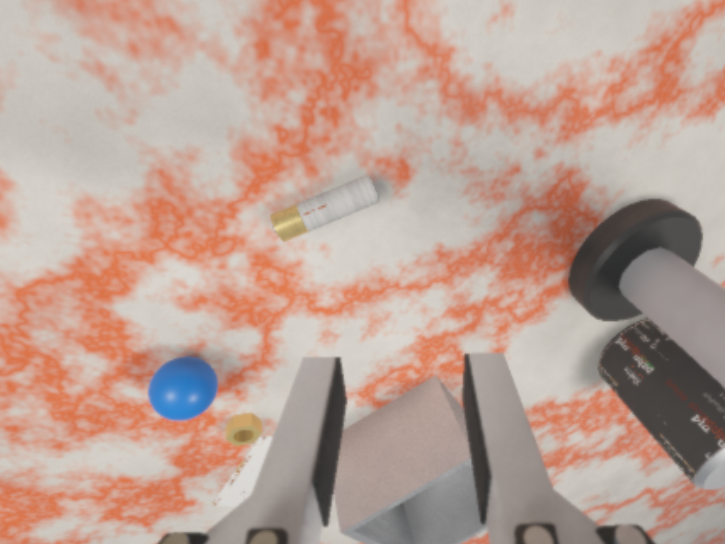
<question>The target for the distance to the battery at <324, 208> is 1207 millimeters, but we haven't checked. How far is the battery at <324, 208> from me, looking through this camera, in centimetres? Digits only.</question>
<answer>19.6</answer>
